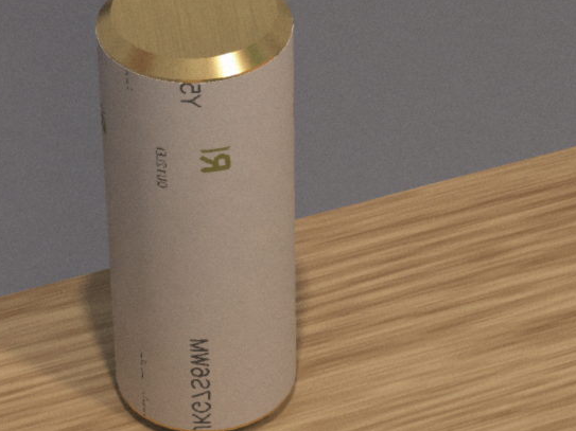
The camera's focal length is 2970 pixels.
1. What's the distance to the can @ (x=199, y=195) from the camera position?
80.2 centimeters.
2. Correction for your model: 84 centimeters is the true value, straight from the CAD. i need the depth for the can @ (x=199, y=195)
84 centimeters from the camera.
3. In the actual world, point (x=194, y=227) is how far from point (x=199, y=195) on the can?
It comes to 1.2 centimeters.
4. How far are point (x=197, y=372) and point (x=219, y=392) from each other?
1 centimeter
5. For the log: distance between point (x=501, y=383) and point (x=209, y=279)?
It comes to 11.3 centimeters.
